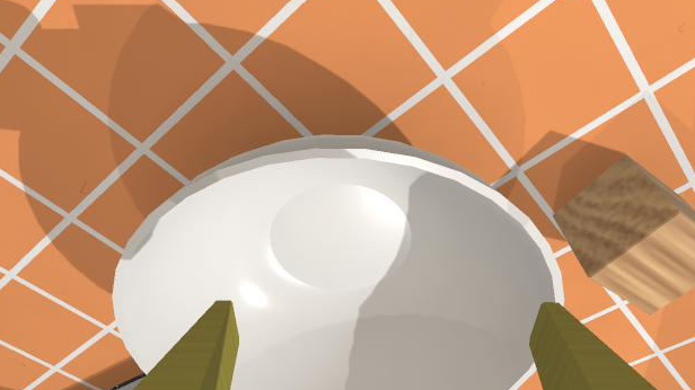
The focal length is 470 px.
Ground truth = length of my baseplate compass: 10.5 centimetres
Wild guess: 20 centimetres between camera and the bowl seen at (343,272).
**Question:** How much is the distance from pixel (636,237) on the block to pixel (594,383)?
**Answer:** 9.1 centimetres

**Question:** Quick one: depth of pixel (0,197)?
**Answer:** 20.6 centimetres

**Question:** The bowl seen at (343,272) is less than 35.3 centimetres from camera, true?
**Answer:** yep

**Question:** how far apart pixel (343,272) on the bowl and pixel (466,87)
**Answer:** 10.4 centimetres

